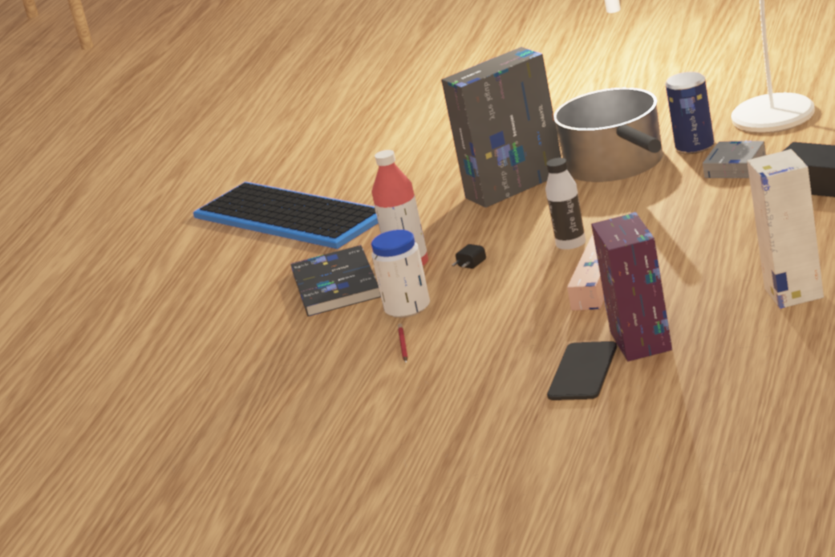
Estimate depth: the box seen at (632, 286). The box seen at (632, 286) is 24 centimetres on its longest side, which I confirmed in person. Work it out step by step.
Physical size = 24.0 cm (your figure)
Edges: (620, 216), (644, 356)
Apparent size = sqrt((644 - 620)^2 + (356 - 216)^2) = 142 px
Focal length ≈ 2060 px
Distance from the camera = focal length * physical size / apparent size = 2060 * 24.0 / 142 = 348.2 cm
